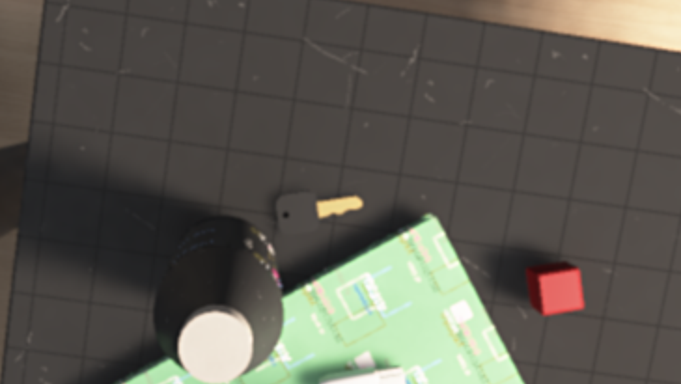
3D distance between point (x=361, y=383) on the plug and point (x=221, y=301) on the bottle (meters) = 0.169
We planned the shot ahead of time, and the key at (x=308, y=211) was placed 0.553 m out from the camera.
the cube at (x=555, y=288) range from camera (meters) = 0.552
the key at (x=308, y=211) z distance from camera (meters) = 0.553
